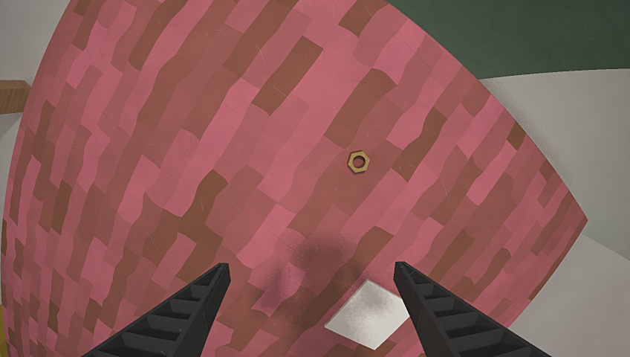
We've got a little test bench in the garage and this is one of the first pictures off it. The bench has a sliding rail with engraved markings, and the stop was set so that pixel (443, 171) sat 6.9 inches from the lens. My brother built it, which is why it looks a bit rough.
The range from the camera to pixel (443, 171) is 6.9 inches.
